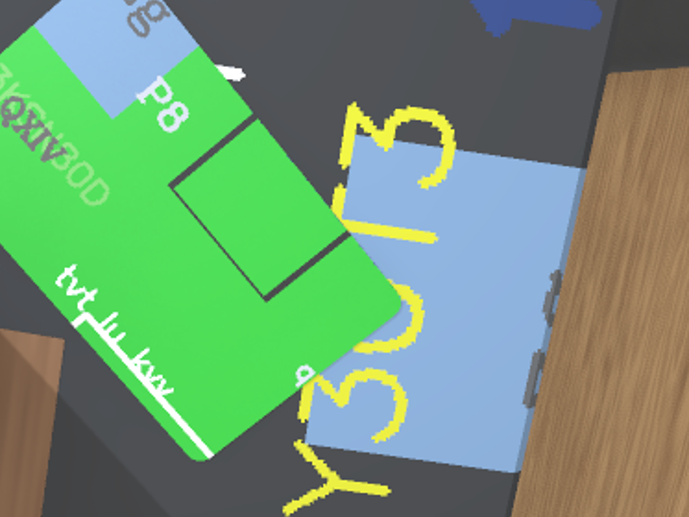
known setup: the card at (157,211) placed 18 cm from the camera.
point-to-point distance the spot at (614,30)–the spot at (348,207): 6 cm.
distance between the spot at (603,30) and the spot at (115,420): 13 cm.
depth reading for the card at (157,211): 18 cm.
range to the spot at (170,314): 18 cm.
